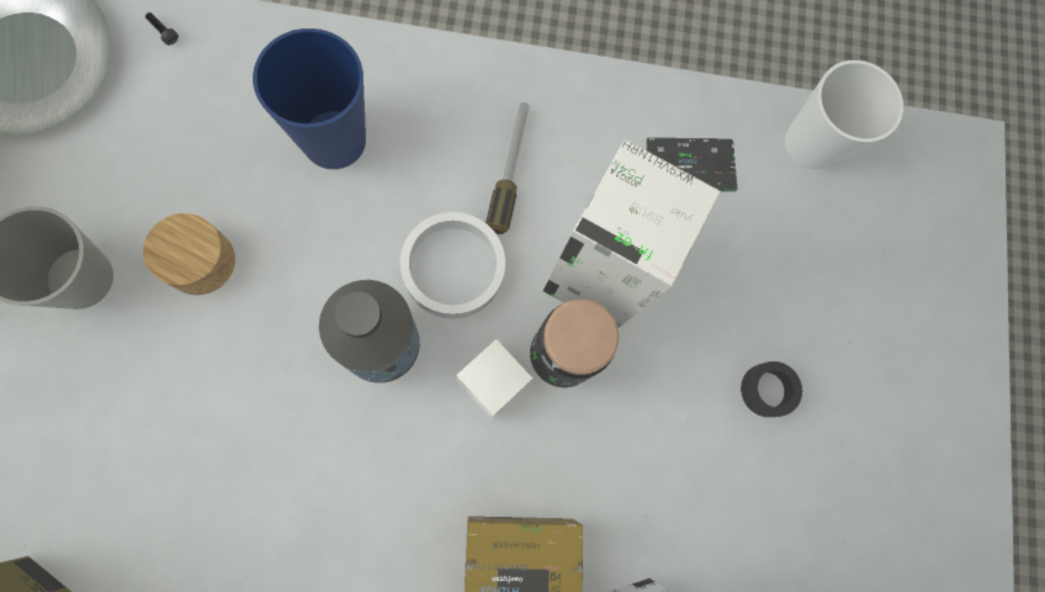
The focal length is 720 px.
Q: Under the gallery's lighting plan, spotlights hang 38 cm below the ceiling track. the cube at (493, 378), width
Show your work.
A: Depth ≈ 58.8 cm
Opposite edges: (473, 396), (514, 359)
Apparent size = √((514 − 473)² + (396 − 359)²) = 55 px
Real size = depth × apparent size ÷ focal length = 58.8 × 55 ÷ 720 = 4.5 cm
